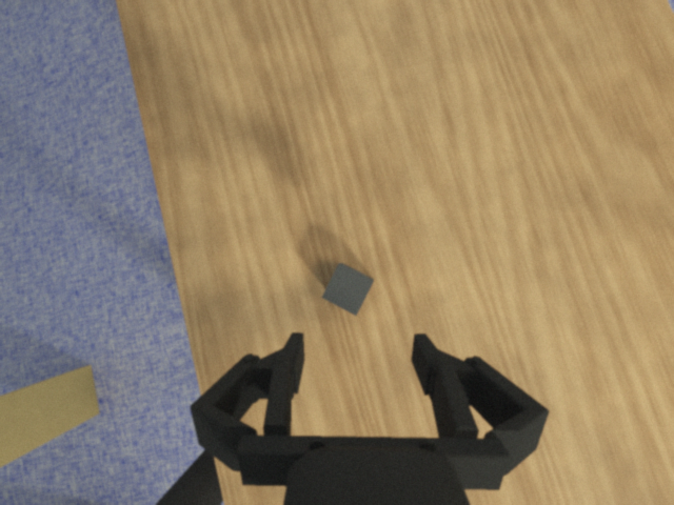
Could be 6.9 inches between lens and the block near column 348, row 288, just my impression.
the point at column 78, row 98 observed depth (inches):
50.9
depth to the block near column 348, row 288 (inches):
8.5
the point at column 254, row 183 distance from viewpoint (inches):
10.7
